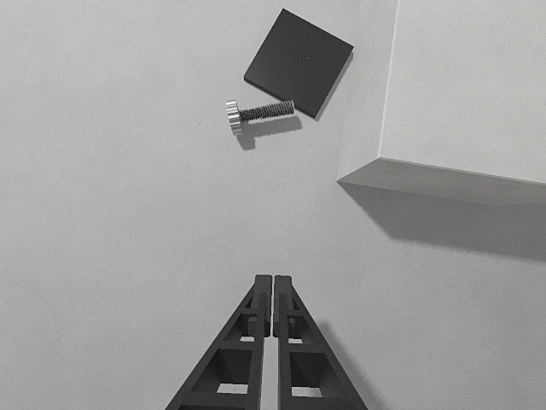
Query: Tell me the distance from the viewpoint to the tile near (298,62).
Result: Somewhere near 170 mm.
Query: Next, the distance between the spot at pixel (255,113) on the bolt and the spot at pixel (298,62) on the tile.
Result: Roughly 55 mm in a straight line.
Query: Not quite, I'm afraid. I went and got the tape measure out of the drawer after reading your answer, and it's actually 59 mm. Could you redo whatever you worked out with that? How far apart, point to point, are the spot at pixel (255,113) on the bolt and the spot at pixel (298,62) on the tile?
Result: It comes to 59 mm.
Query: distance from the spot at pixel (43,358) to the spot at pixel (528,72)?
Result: I get 363 mm.
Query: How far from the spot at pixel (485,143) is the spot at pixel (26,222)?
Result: It comes to 312 mm.
